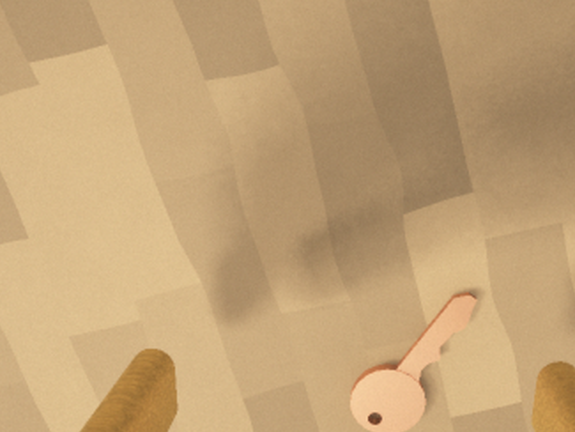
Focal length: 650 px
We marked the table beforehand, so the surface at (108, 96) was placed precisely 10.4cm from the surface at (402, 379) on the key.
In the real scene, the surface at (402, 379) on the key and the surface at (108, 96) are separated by 10.4cm, point to point.
